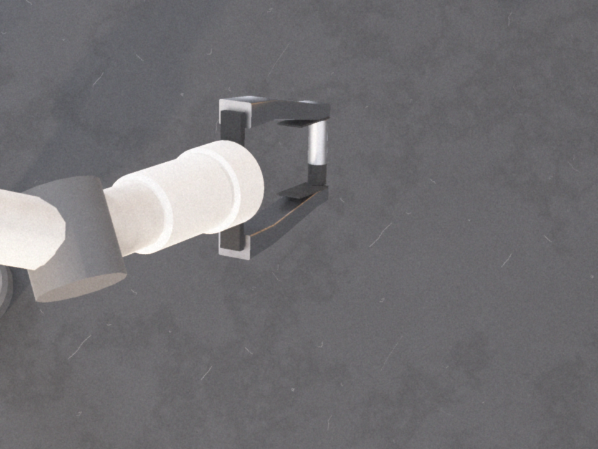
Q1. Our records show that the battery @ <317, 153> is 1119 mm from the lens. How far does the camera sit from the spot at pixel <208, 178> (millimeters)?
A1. 983 mm

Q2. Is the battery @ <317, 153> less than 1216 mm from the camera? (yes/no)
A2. Yes

